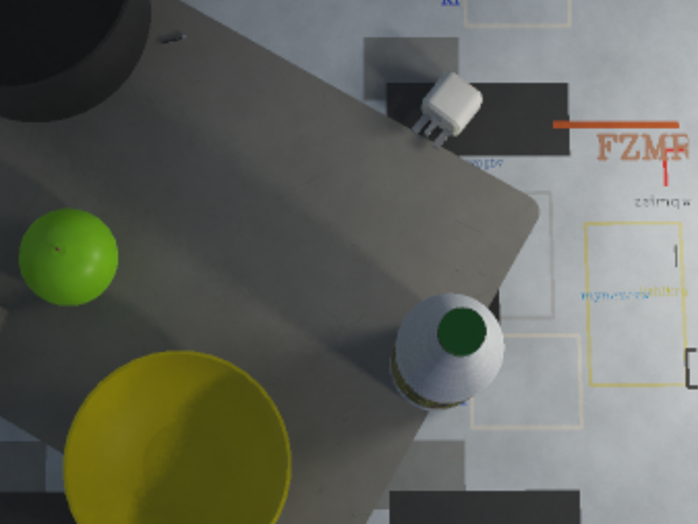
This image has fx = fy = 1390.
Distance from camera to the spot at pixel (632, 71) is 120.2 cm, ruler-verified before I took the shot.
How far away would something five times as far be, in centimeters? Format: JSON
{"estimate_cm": 601}
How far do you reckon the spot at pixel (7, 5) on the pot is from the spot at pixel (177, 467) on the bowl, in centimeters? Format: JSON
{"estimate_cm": 42.8}
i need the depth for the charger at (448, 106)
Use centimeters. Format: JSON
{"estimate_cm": 115.4}
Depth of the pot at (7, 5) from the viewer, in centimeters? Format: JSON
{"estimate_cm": 120.9}
